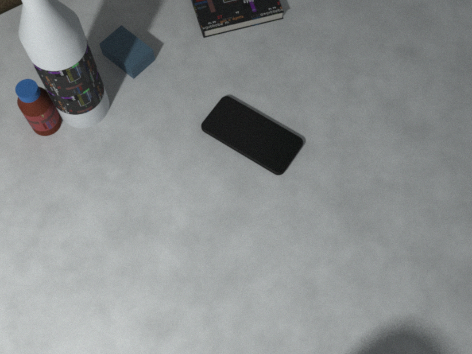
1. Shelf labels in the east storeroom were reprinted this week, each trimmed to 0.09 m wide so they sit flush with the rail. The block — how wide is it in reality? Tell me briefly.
Looks like 0.05 m.
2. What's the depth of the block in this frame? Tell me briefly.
Depth: 0.93 m.
